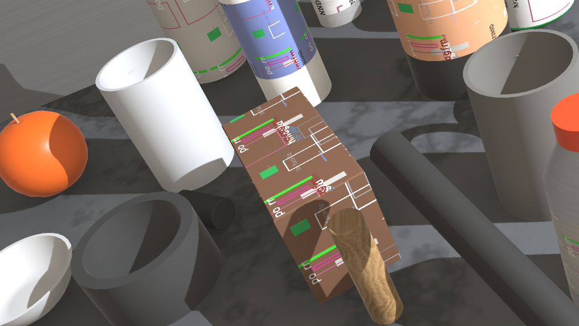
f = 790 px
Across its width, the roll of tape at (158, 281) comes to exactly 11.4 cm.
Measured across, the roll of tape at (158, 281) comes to 11.4 cm.
